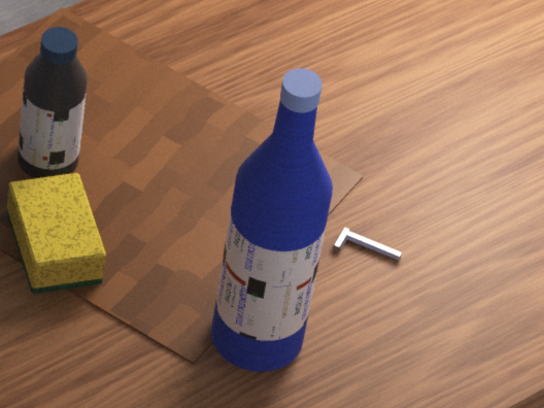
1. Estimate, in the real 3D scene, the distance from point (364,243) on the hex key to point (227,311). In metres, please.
~0.18 metres
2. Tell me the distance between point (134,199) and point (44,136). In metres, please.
Approximately 0.1 metres.
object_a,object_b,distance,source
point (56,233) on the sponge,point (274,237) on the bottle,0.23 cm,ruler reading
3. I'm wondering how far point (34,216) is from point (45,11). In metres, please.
It's about 1.19 metres.
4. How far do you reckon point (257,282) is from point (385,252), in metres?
About 0.21 metres apart.
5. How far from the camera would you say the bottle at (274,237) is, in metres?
Close to 2.51 metres.
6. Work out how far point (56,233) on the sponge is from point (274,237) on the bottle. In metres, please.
0.23 cm can't be right. It looks like about 0.23 metres.
